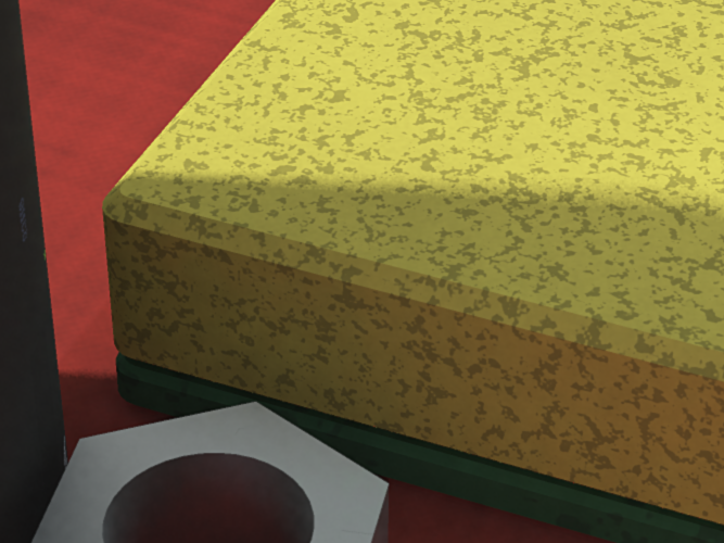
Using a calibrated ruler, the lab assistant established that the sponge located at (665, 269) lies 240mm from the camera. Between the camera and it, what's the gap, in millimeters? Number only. 240
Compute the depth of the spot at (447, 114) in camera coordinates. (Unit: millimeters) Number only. 262
